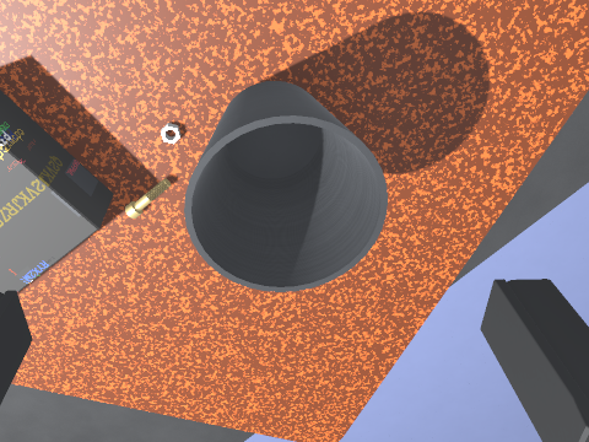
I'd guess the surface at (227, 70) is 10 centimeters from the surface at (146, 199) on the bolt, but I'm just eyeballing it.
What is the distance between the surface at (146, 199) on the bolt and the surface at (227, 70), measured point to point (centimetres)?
8.9 centimeters

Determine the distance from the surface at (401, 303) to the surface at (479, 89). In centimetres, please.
15.6 centimeters

